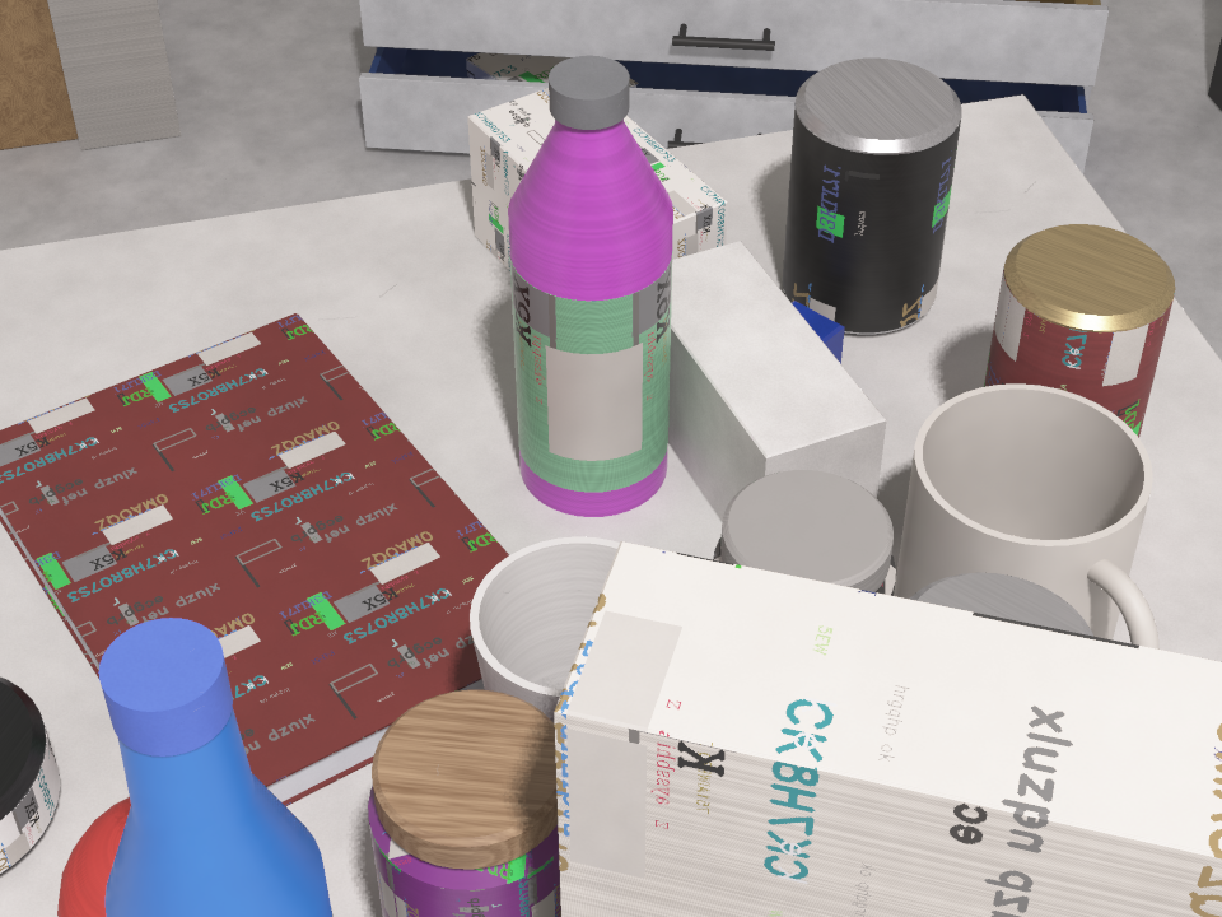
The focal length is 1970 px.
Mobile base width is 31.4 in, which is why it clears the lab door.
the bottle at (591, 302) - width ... 2.5 in.
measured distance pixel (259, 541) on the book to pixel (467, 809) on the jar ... 9.9 in.
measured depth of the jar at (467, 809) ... 23.2 in.
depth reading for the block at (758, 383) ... 31.6 in.
